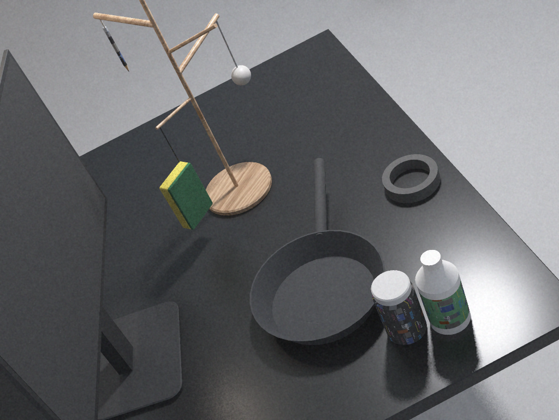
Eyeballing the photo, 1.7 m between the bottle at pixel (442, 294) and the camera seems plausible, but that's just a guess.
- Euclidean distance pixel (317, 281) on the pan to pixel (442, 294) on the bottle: 0.29 m.
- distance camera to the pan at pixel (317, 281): 1.49 m.
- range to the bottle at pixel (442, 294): 1.26 m.
